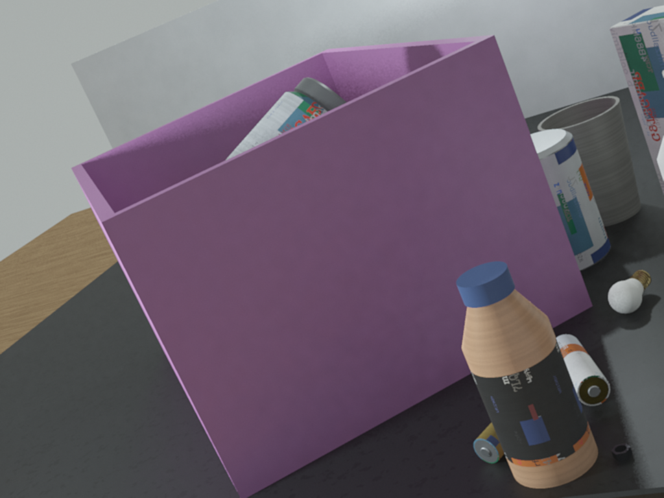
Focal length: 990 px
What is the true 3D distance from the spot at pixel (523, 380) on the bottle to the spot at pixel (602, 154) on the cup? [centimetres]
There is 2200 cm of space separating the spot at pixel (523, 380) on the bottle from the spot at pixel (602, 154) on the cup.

That 2200 cm doesn't fit this picture. I'd estimate 37.8 cm.

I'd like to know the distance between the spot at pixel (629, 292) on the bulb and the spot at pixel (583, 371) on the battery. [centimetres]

10.9 cm.

